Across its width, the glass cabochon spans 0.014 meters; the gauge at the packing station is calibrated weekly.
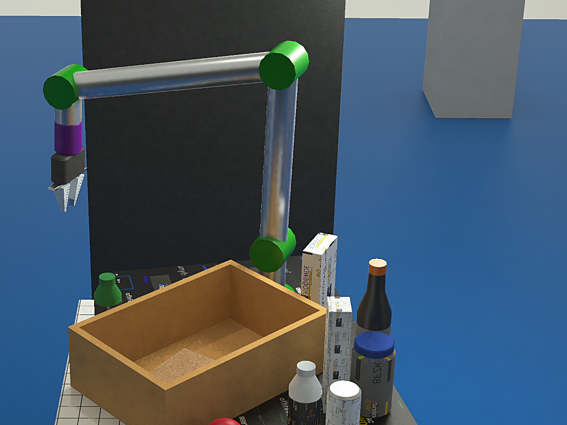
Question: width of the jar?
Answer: Roughly 0.07 meters.

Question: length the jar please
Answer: Roughly 0.15 meters.

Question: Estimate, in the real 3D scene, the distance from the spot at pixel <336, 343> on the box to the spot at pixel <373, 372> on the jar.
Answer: Roughly 0.08 meters.

